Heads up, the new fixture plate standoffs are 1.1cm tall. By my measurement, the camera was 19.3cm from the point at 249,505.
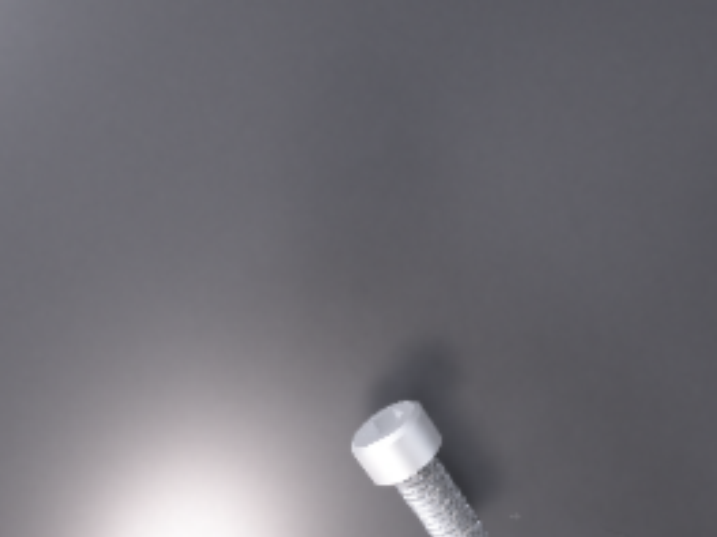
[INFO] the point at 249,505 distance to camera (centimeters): 19.3
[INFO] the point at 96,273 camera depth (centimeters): 18
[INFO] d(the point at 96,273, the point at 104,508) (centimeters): 7.5
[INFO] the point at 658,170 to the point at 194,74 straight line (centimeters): 12.5
